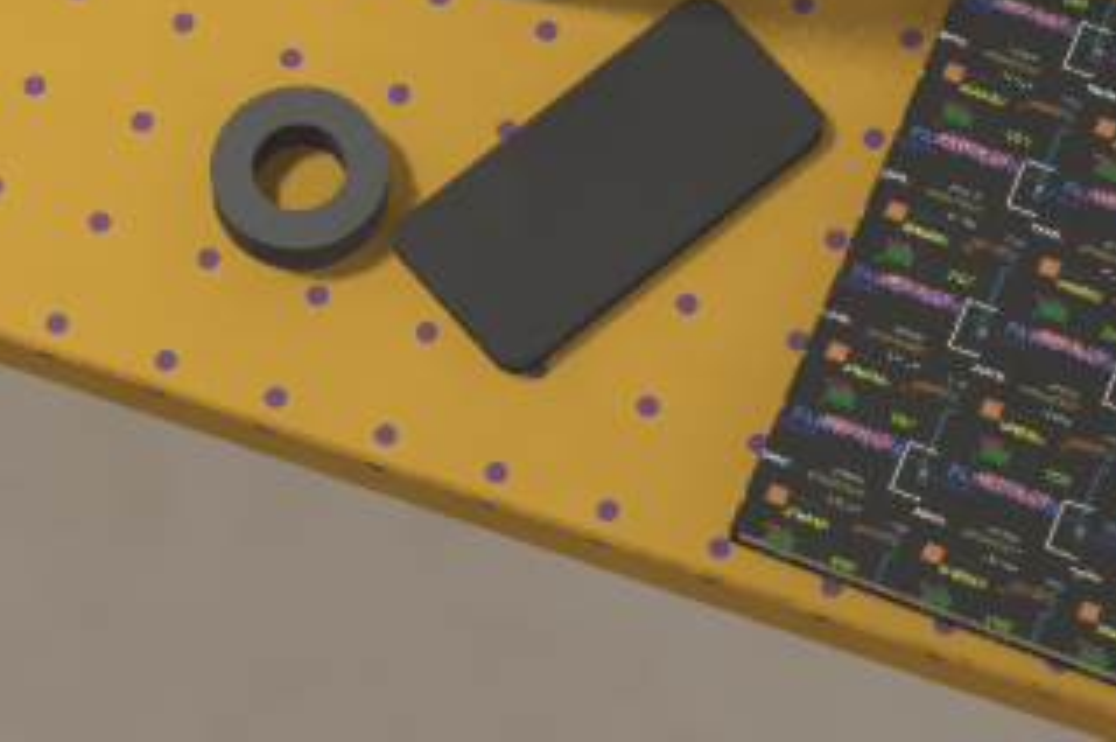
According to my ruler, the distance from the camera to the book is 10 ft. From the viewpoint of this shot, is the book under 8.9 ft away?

no

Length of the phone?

around 0.5 ft

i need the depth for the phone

around 10.1 ft

